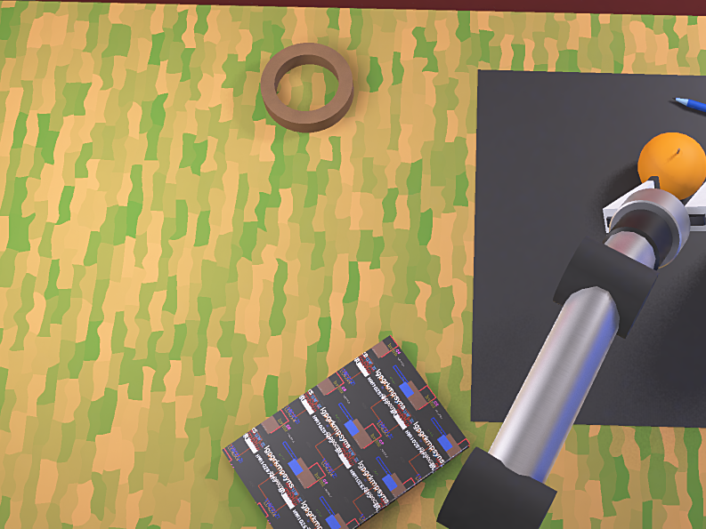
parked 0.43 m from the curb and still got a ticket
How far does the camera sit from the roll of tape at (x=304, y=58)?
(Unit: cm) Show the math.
Physical span ≈ 10.6 cm
Edges: (262, 94), (352, 81)
Span in the image = sqrt((352 - 262)^2 + (94 - 81)^2) = 91 px
Focal length ≈ 1310 px
Depth = focal length * physical span / span in the image = 1310 * 10.6 / 91 = 152.6 cm
